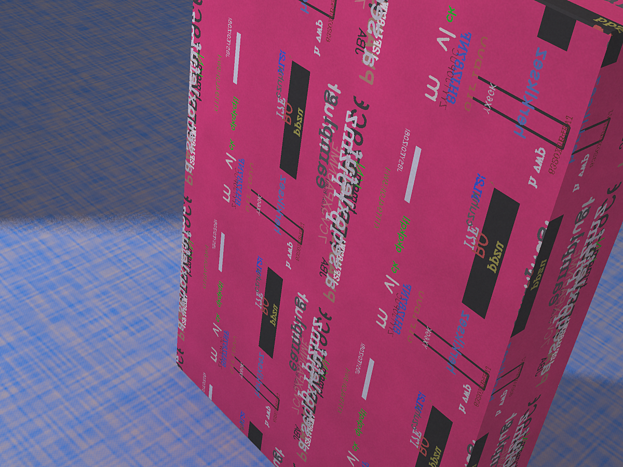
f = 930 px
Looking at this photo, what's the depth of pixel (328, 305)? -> 396 mm
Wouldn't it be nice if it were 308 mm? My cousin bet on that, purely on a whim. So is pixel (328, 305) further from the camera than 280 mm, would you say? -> Yep
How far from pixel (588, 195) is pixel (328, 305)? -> 133 mm
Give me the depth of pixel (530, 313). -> 321 mm
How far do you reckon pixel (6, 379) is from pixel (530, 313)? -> 308 mm
